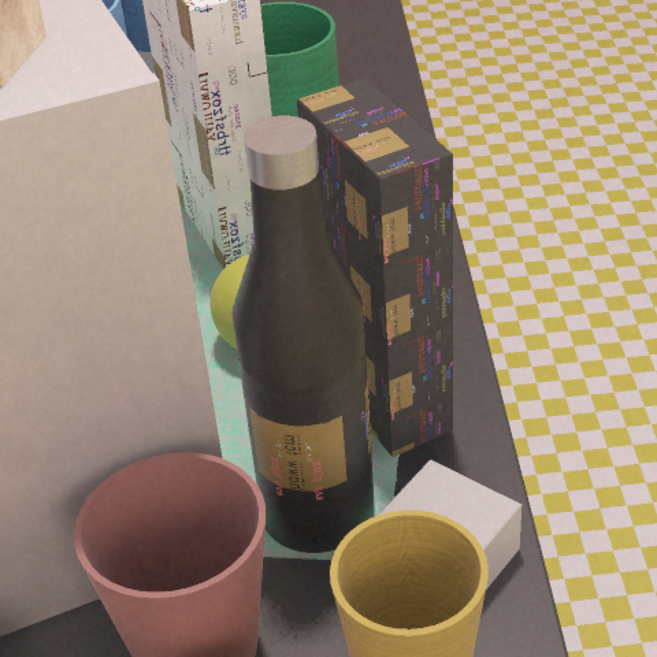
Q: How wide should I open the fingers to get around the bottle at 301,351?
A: around 5.8 cm
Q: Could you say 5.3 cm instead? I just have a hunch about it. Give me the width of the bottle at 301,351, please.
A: around 5.8 cm
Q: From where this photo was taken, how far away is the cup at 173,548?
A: around 61.9 cm
